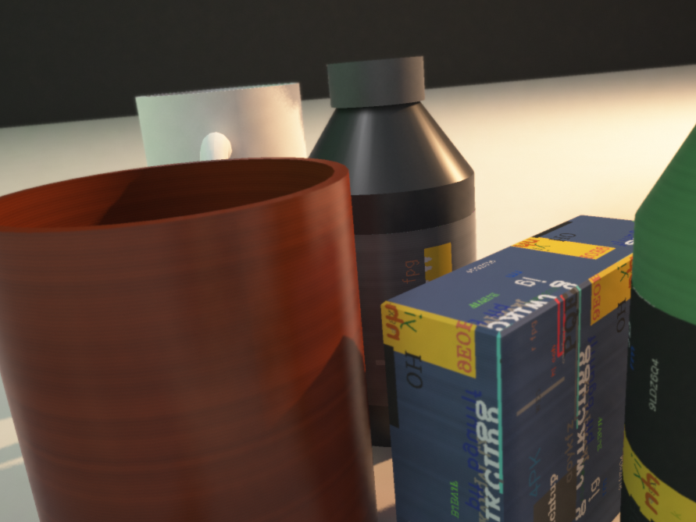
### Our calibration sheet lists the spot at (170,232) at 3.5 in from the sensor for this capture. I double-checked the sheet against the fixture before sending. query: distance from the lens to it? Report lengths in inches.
3.5 in.

